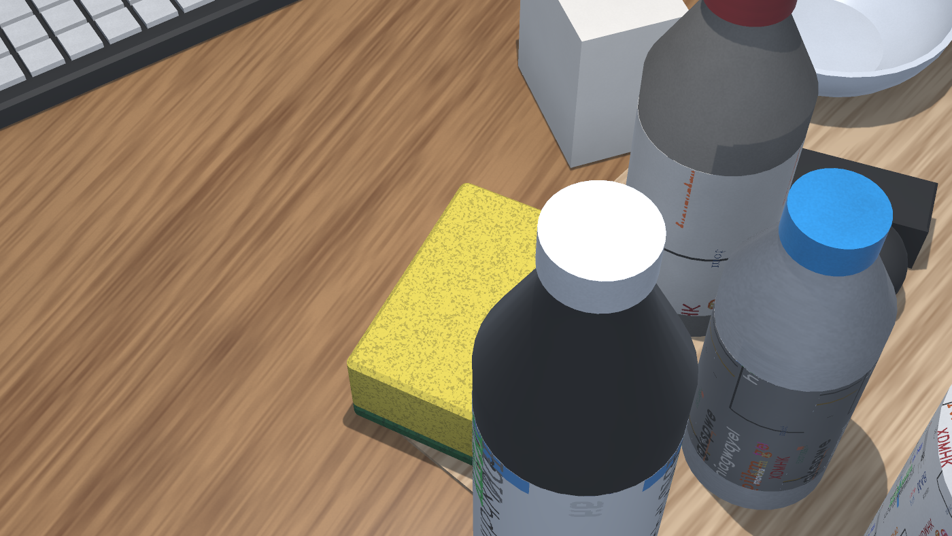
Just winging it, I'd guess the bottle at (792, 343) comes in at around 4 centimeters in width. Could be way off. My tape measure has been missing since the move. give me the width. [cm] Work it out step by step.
Distance from the camera ≈ 39.8 cm
Endpoints: (714, 301), (871, 373)
Size in the image = √((871 − 714)² + (373 − 301)²) = 173 px
Focal length ≈ 1270 px
True size = distance from the camera × size in the image ÷ focal length = 39.8 × 173 ÷ 1270 = 5.4 cm
